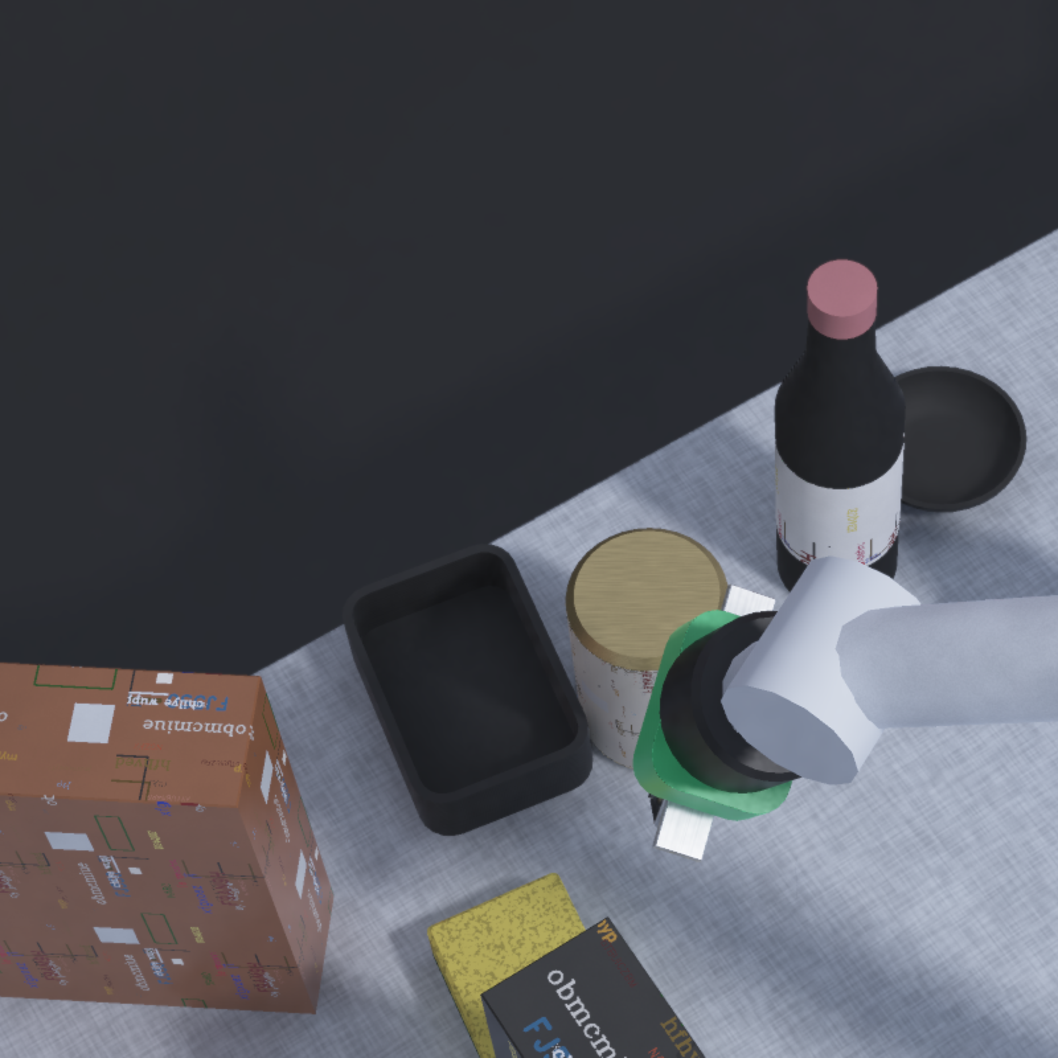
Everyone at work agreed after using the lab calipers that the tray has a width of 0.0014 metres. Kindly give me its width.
0.0014 metres can't be right. It looks like about 0.09 metres.
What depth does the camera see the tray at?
1.42 metres
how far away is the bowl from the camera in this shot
1.5 metres
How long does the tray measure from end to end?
0.13 metres
